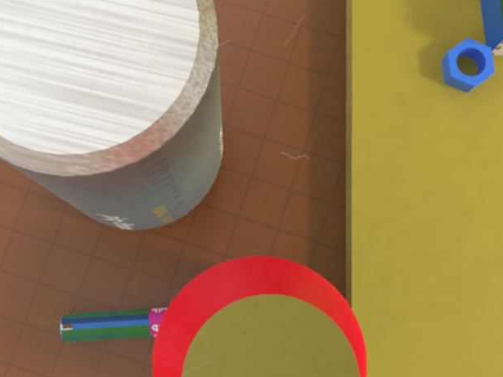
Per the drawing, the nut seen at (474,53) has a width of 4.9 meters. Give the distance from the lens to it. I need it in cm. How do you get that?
4.9 meters can't be right, so I'll go by the picture.
Actual size ≈ 2.0 cm
Endpoints: (444, 81), (491, 48)
Size in the image = √((491 - 444)² + (81 - 48)²) = 57 px
Focal length ≈ 730 px
Distance = focal length · actual size / size in the image = 730 · 2.0 / 57 = 25.6 cm
